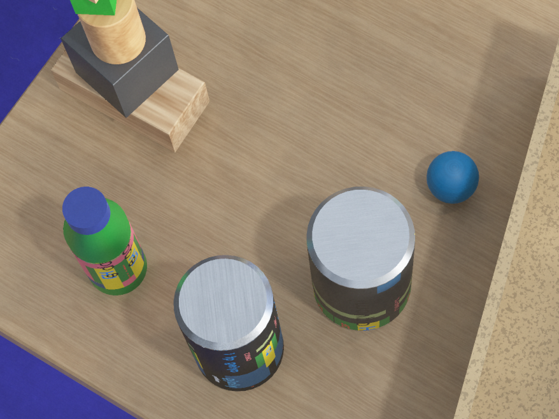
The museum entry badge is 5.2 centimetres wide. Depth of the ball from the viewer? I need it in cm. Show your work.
Actual size ≈ 3.9 cm
Opposite edges: (434, 195), (471, 158)
Size in pixels = sqrt((471 - 434)^2 + (195 - 158)^2) = 52 px
Focal length ≈ 1370 px
Distance from the camera = focal length * actual size / size in pixels = 1370 * 3.9 / 52 = 102.8 cm
